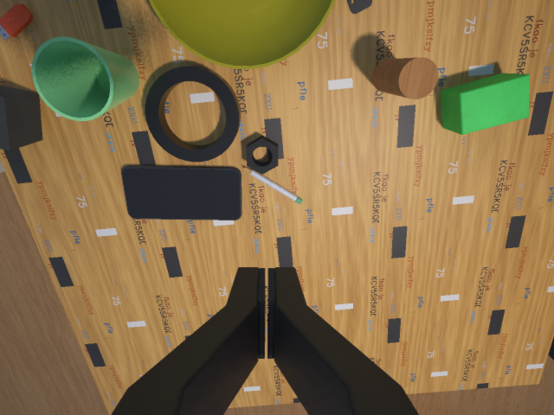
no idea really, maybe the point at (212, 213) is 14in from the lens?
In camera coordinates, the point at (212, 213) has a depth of 17in.
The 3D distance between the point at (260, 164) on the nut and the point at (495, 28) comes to 12in.
